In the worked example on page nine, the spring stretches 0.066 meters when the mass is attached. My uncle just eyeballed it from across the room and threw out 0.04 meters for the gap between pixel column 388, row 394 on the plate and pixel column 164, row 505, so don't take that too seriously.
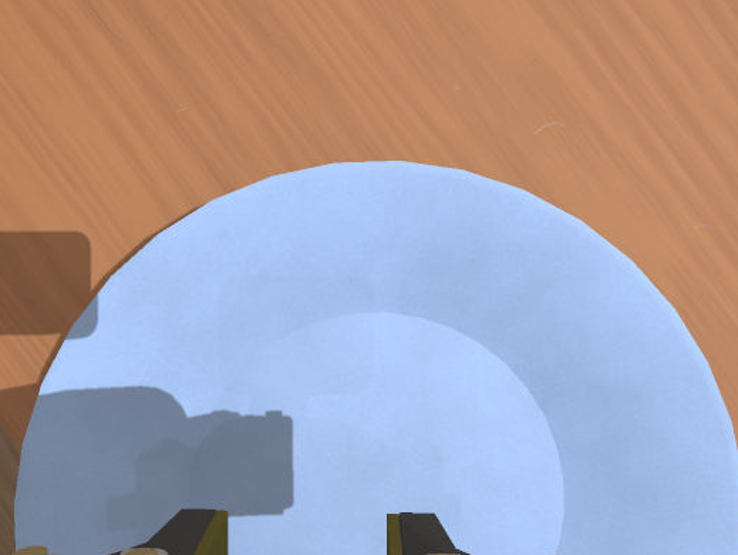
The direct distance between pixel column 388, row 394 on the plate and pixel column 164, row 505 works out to 0.07 meters.
